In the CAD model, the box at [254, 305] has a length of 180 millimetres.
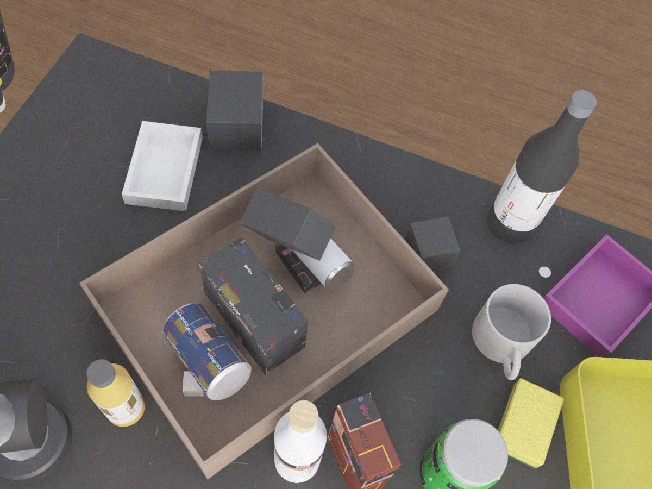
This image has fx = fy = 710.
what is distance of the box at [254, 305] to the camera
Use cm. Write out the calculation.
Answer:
Real size: about 18.0 cm (your figure)
Edges: (216, 252), (292, 355)
Apparent size = sqrt((292 - 216)^2 + (355 - 252)^2) = 128 px
Depth = focal length * real size / apparent size = 710 * 18.0 / 128 = 99.8 cm
